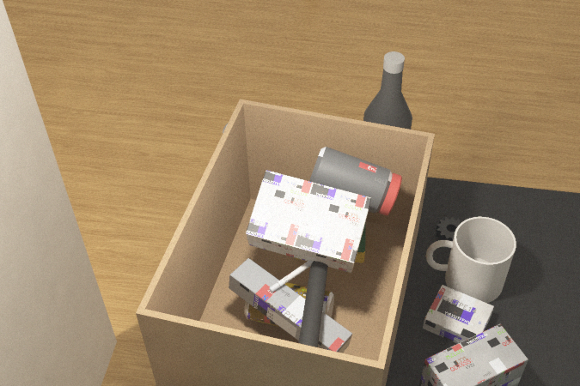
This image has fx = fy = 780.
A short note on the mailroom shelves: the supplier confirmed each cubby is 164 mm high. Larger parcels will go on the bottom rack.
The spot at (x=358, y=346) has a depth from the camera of 1143 mm.
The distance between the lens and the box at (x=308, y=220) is 1077 mm.
